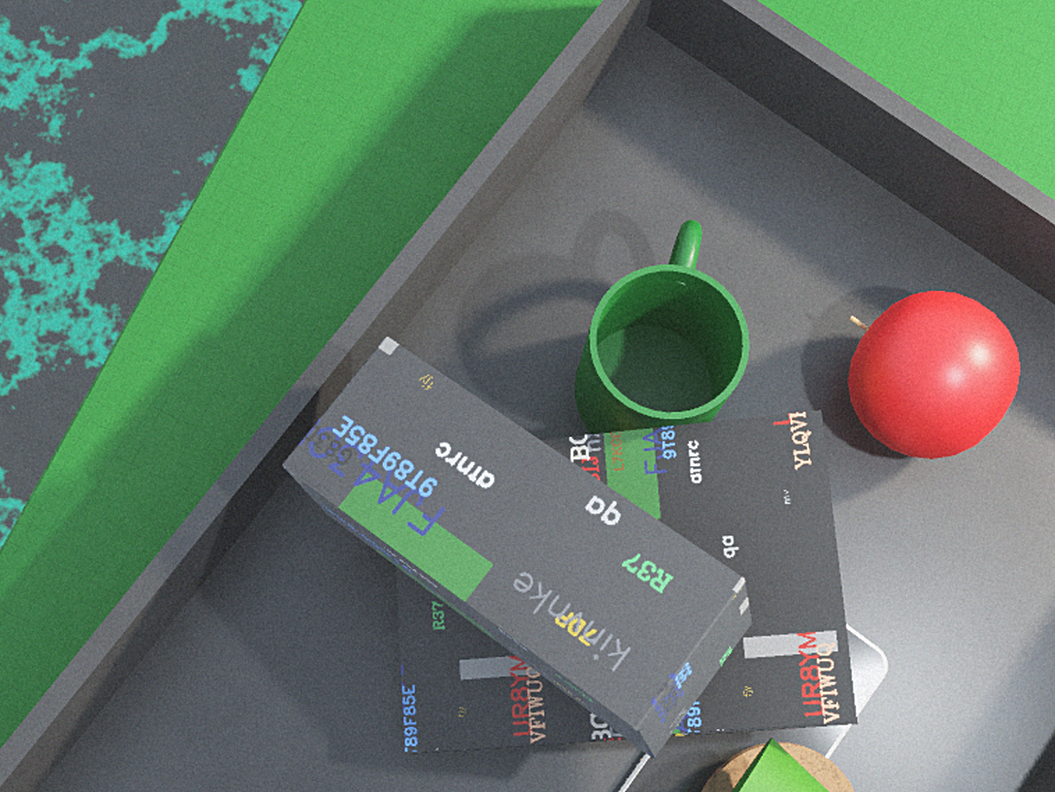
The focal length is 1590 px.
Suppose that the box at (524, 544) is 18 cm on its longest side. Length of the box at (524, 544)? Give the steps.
Actual size ~ 18.0 cm (your figure)
So the length is 18.0 cm.
